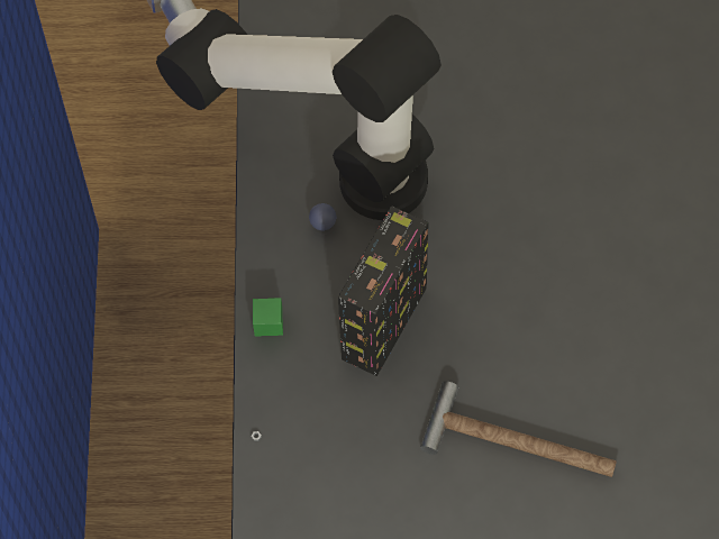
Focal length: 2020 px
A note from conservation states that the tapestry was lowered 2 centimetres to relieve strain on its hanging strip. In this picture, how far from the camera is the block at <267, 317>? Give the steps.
True size ≈ 4.4 cm
Edge pixels: (253, 316), (282, 316)
Size in pixels = 282 − 253 = 29 px
Distance = focal length × true size ÷ size in pixels = 2020 × 4.4 ÷ 29 = 306.5 cm
